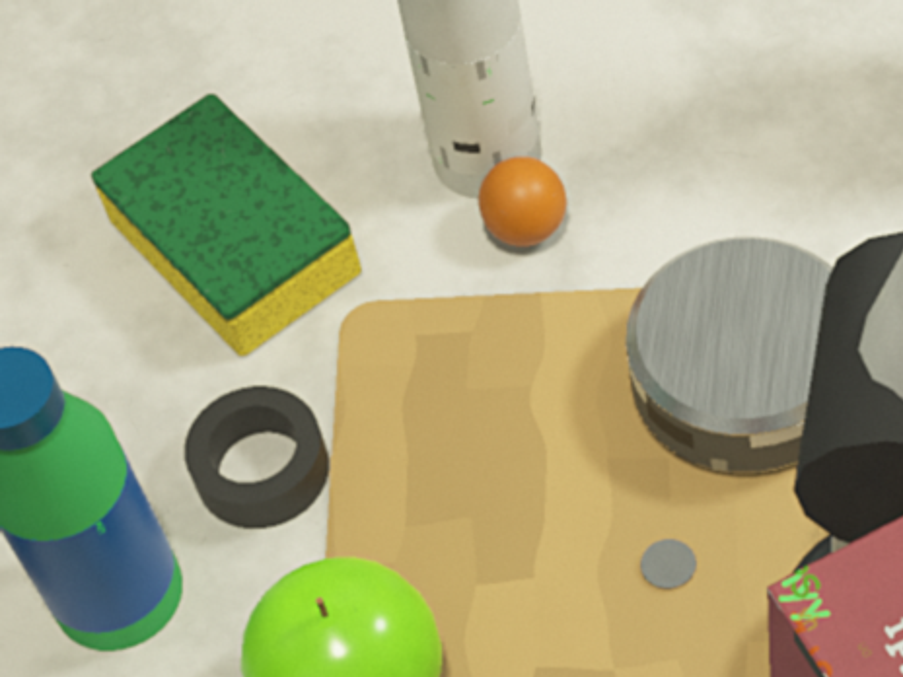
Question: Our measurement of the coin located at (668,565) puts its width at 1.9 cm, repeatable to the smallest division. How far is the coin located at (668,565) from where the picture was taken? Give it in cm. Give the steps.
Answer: Actual size ~ 1.9 cm (from the question)
Edges: (641, 564), (695, 564)
Size in pixels = 695 - 641 = 54 px
Focal length ~ 2320 px
Distance = focal length * actual size / size in pixels = 2320 * 1.9 / 54 = 81.6 cm
